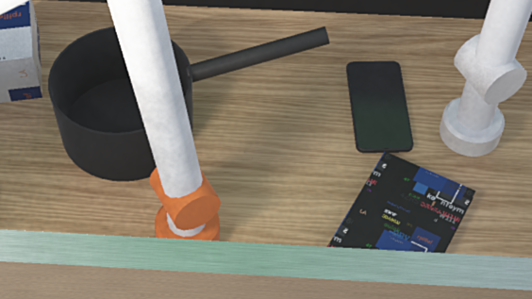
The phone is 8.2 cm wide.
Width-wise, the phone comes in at 8.2 cm.
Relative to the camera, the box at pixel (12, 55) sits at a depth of 136.9 cm.
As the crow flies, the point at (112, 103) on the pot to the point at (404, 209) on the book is 44.9 cm.
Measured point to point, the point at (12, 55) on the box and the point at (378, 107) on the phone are 52.8 cm apart.
